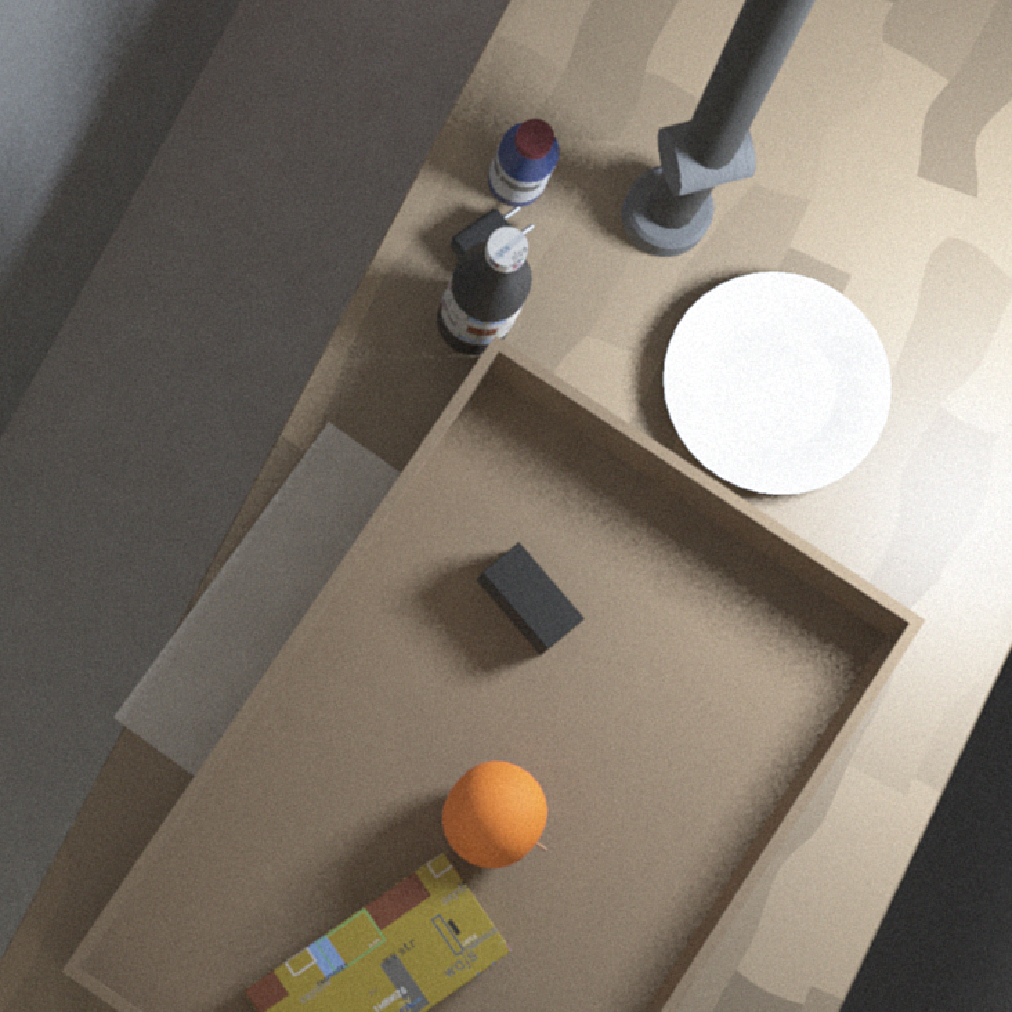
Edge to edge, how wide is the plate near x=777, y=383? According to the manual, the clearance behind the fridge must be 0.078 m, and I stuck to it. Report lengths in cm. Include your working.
Distance from the camera: about 228.1 cm
Opposite edges: (696, 302), (857, 463)
Apparent size = sqrt((857 - 696)^2 + (463 - 302)^2) = 228 px
Focal length: about 2820 px
True size = distance from the camera * apparent size / focal length = 228.1 * 228 / 2820 = 18.4 cm
